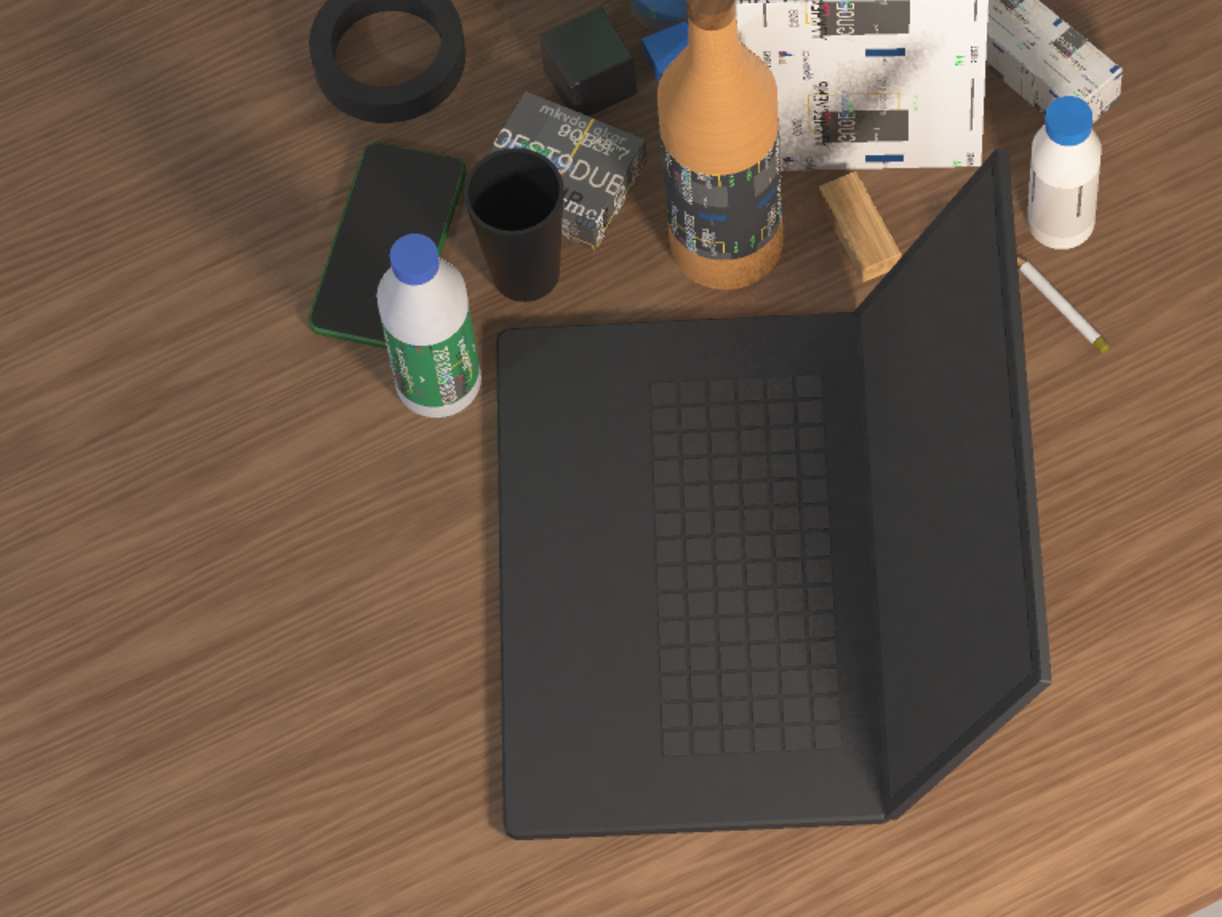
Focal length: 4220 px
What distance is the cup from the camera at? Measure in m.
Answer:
Maybe 2.8m.
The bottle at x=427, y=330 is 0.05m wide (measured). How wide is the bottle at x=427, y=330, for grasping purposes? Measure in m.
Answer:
0.05m
